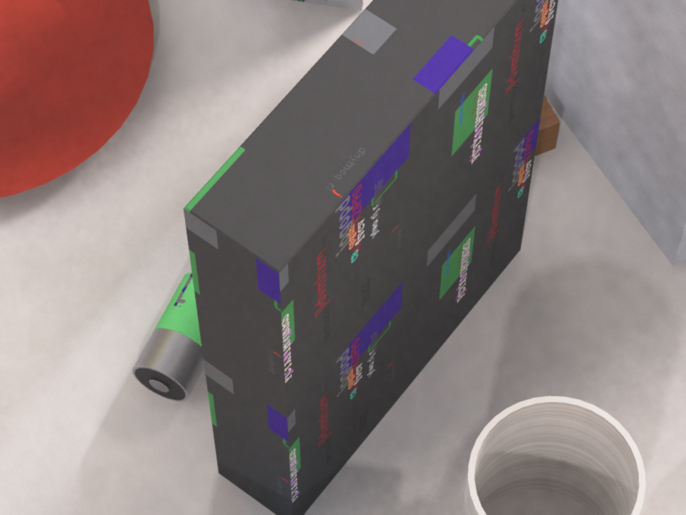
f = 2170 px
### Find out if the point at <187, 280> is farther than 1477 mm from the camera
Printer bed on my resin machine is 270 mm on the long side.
no

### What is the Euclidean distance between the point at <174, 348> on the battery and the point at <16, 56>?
225 mm

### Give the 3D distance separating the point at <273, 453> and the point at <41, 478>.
150 mm

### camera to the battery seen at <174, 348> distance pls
1128 mm

